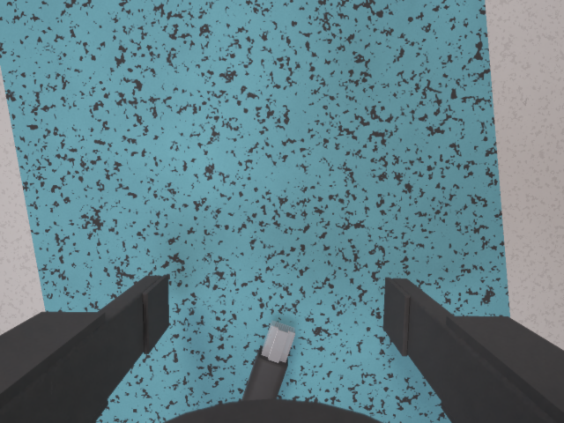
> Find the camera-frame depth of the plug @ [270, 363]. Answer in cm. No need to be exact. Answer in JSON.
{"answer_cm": 16}
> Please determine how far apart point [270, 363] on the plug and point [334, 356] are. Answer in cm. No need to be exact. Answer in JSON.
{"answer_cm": 3}
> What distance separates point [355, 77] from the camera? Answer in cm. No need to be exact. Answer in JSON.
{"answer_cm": 16}
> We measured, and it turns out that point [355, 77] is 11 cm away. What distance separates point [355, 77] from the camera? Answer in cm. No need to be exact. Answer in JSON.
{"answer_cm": 11}
